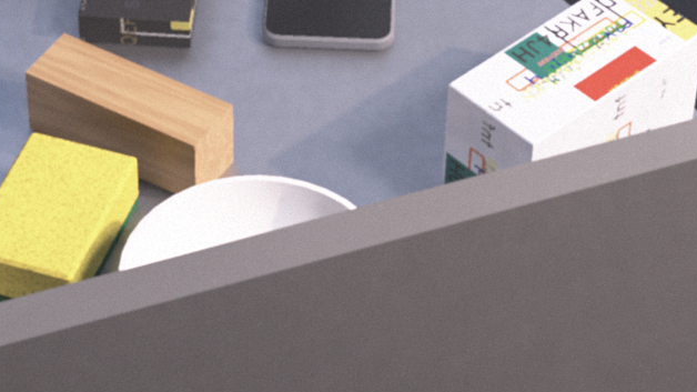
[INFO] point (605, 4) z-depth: 1.49 m
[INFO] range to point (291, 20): 1.57 m
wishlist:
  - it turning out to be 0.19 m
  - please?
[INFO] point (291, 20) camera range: 1.57 m
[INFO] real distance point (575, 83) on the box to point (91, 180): 0.26 m
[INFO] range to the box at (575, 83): 1.44 m
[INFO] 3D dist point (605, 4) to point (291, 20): 0.19 m
